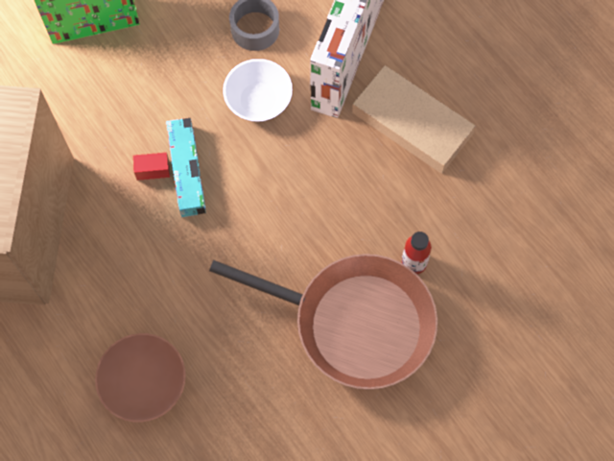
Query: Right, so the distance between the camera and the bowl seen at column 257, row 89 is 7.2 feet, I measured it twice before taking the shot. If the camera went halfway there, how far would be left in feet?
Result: 3.6
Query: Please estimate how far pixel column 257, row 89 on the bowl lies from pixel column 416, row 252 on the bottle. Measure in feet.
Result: 1.5
